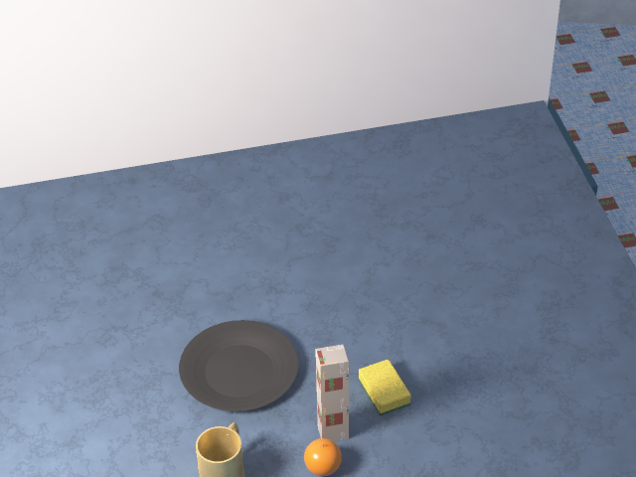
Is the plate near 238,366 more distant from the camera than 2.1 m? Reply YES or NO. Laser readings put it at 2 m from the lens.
NO

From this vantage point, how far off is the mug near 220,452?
1.86 m

